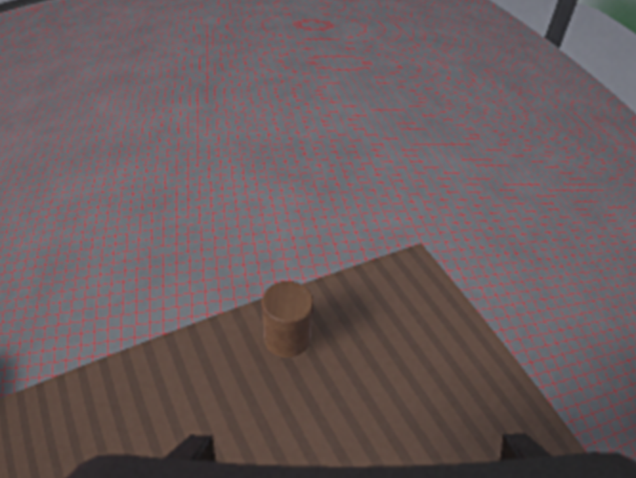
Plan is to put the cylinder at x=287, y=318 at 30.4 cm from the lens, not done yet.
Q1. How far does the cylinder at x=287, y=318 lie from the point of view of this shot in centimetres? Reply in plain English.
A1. The cylinder at x=287, y=318 has a depth from the camera of 23.7 cm.

